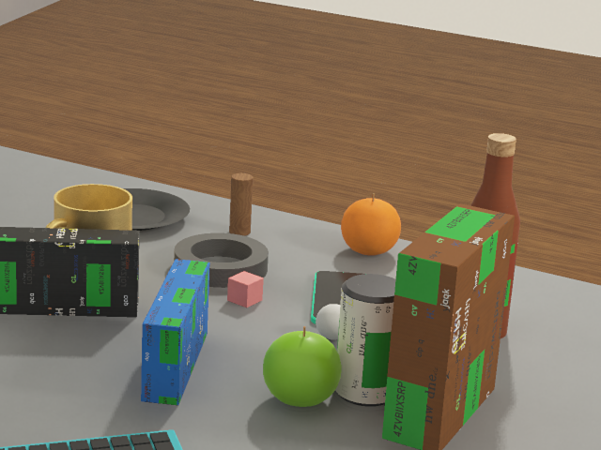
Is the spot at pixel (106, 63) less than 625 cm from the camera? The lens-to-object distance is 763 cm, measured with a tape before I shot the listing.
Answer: no
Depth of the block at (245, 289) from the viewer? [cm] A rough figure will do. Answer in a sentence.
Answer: It's 225 cm away.
